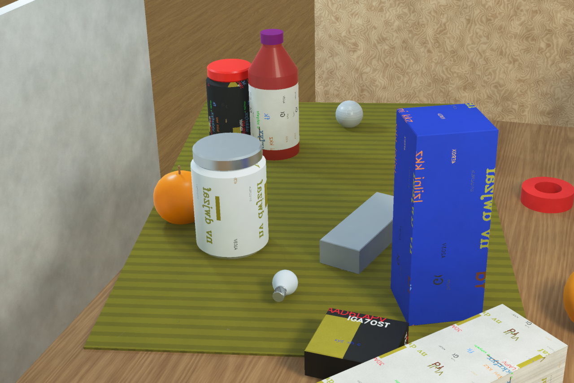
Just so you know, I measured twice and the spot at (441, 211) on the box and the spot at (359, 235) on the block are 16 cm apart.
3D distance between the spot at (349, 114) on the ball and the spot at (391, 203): 28.1 cm
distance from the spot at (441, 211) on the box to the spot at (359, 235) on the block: 16 cm
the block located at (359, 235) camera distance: 90.7 cm
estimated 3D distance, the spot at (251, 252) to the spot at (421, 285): 20.7 cm
